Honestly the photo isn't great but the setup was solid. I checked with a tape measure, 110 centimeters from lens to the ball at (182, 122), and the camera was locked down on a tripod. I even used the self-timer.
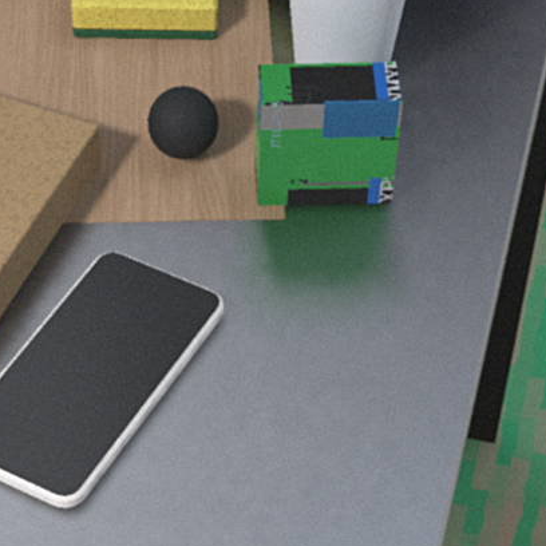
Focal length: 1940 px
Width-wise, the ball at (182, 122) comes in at 4 centimeters.
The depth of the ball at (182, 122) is 110 centimeters.
